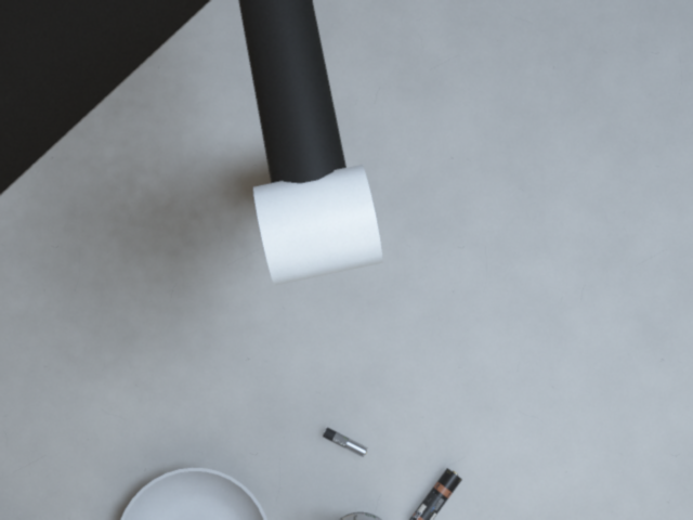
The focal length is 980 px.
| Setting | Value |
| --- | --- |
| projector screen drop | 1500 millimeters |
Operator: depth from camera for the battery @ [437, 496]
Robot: 924 millimeters
